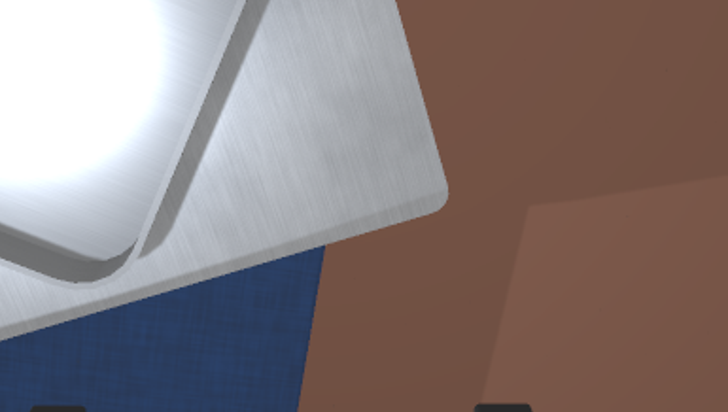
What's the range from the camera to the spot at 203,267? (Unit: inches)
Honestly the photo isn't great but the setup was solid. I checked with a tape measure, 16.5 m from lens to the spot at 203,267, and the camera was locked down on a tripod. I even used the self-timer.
It looks closer to 16.5 inches, so I'd double-check that 16.5 m.
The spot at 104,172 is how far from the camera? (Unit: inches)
15.4 inches.
